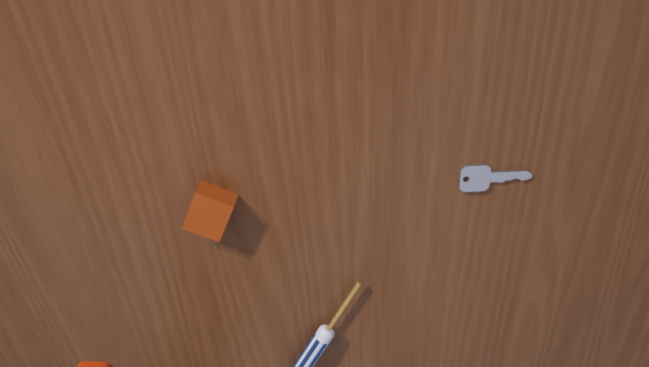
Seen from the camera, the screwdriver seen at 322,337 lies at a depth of 36.4 centimetres.
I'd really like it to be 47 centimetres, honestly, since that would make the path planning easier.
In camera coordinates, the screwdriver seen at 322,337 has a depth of 36.4 centimetres.
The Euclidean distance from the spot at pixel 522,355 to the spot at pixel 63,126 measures 37.3 centimetres.
